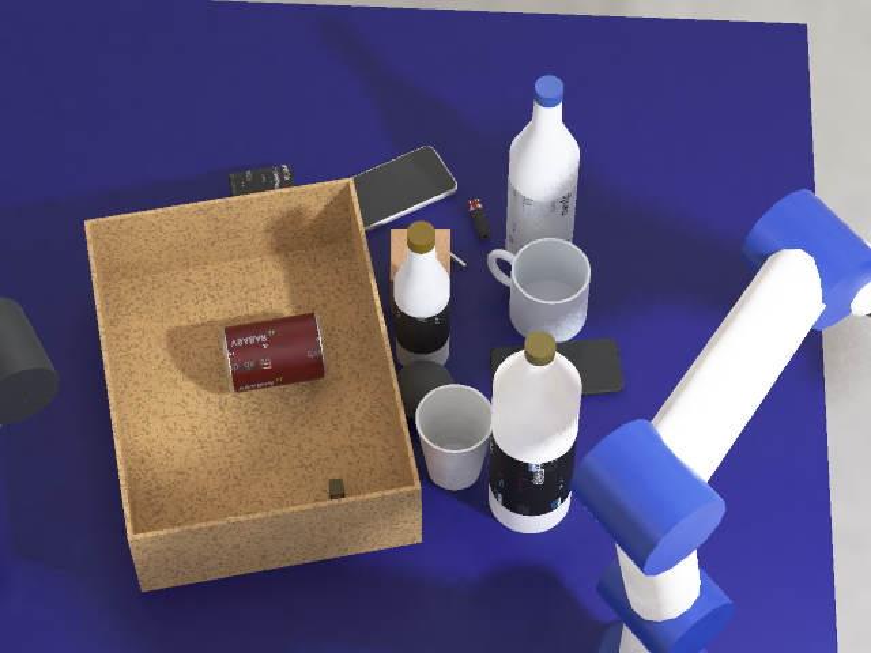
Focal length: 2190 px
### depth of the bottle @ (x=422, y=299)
About 2.32 meters

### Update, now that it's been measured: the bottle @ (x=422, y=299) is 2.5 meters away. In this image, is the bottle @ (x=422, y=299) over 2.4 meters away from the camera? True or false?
True

